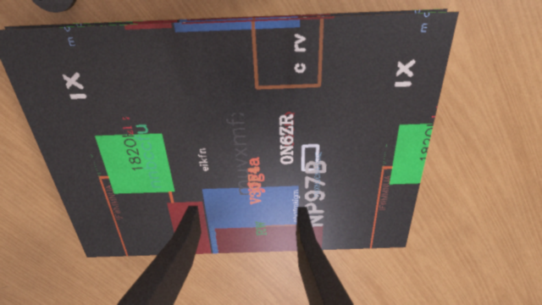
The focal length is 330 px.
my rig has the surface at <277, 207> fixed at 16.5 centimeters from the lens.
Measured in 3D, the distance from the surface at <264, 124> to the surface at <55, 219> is 13 centimeters.
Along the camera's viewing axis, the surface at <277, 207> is 16.5 centimeters out.
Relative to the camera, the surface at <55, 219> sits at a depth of 18 centimeters.
